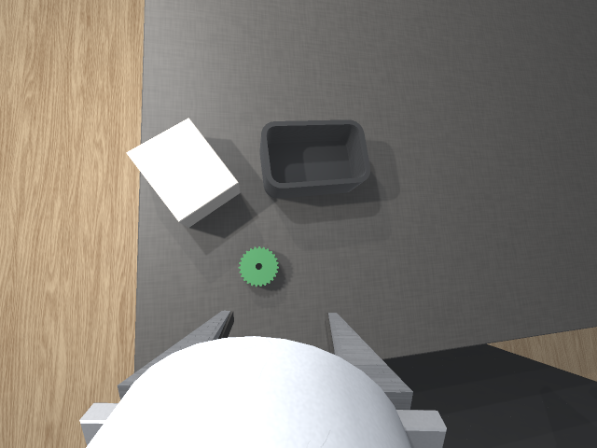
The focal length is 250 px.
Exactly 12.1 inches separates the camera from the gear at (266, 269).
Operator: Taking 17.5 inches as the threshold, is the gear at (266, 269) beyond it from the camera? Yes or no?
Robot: No.
